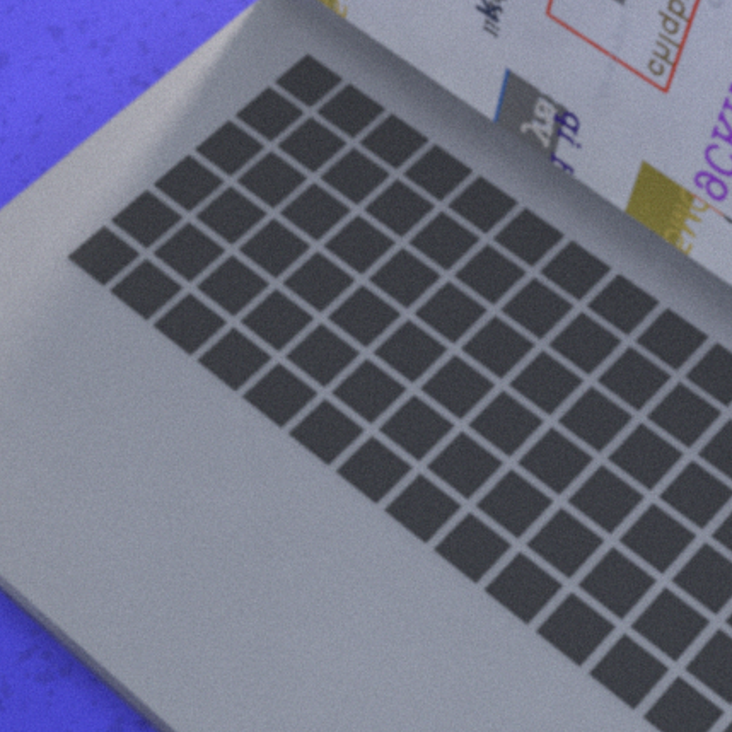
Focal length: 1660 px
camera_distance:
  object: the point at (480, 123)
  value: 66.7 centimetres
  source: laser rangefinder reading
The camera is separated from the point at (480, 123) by 66.7 centimetres.
